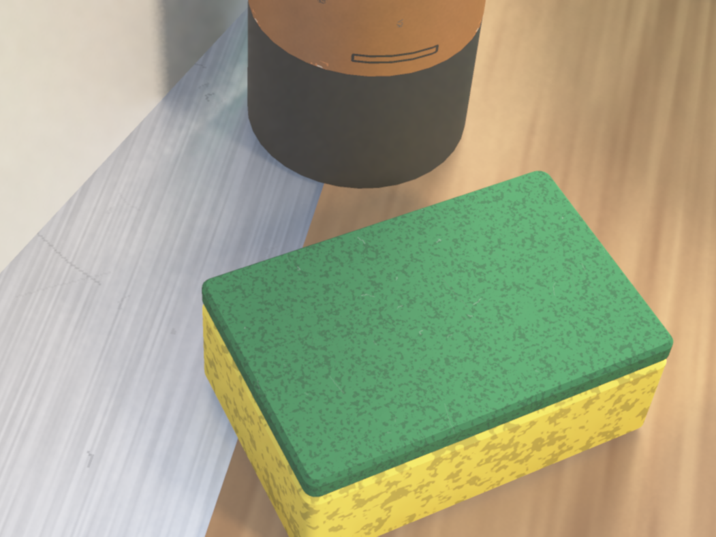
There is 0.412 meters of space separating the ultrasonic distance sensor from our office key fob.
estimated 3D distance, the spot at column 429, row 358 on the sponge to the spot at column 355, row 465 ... 0.031 meters
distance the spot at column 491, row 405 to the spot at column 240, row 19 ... 0.171 meters
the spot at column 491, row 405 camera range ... 0.306 meters
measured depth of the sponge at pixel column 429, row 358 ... 0.313 meters
